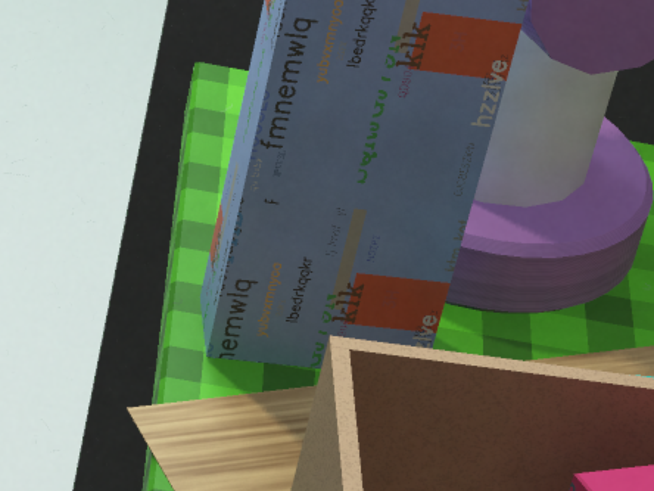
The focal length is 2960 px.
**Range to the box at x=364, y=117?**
Somewhere near 1074 millimeters.

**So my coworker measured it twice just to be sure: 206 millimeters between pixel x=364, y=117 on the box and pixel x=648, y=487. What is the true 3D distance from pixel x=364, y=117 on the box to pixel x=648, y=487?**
The answer is 206 millimeters.

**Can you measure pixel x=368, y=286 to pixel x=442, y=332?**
69 millimeters

